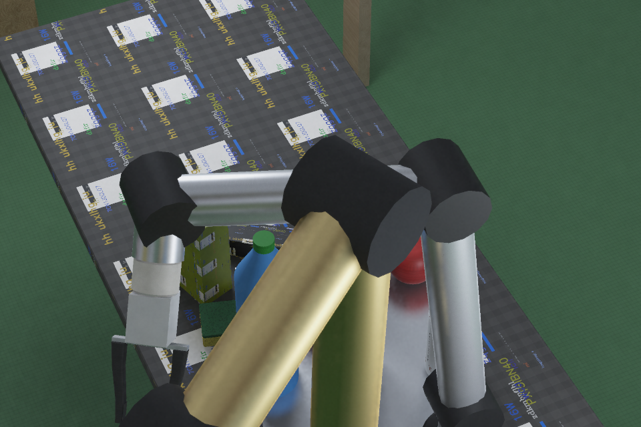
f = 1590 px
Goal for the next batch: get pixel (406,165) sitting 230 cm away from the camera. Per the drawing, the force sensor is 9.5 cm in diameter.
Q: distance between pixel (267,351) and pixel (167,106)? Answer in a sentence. It's about 130 cm.
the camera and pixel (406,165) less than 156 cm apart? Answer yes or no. no
